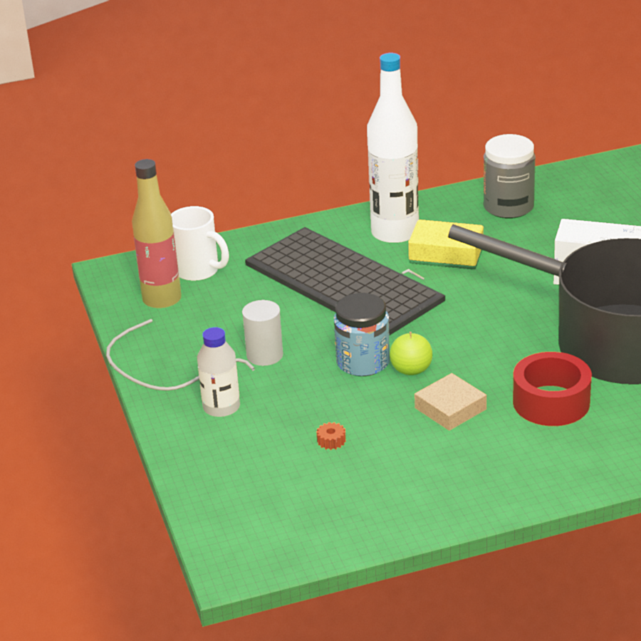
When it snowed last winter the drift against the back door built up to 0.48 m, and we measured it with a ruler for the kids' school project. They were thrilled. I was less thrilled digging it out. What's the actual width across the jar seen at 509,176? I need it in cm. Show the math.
Depth ≈ 258.9 cm
Edges: (483, 176), (534, 176)
Size in pixels = 534 - 483 = 51 px
Focal length ≈ 1640 px
Actual size = depth * size in pixels / focal length = 258.9 * 51 / 1640 = 8.1 cm
